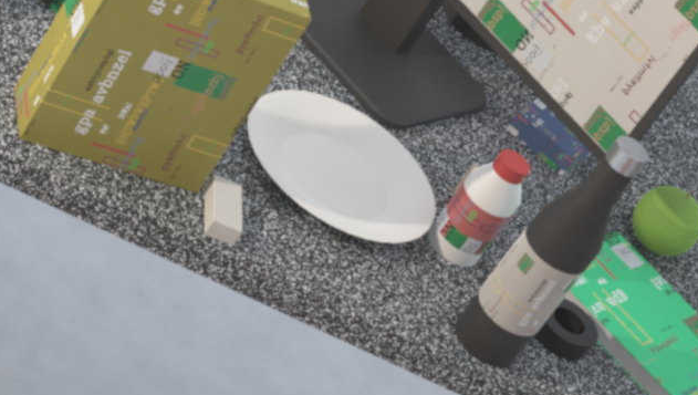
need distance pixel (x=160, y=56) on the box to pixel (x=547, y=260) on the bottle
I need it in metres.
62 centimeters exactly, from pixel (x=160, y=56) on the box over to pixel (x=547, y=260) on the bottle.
0.62m.
